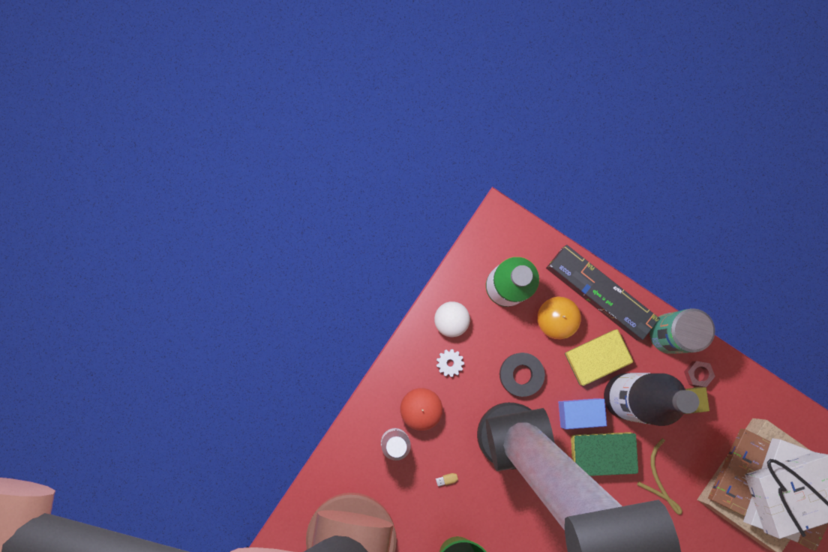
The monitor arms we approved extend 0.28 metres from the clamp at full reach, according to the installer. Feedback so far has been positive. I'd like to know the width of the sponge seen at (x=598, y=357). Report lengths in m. 0.06 metres
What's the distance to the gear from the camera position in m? 1.54 metres
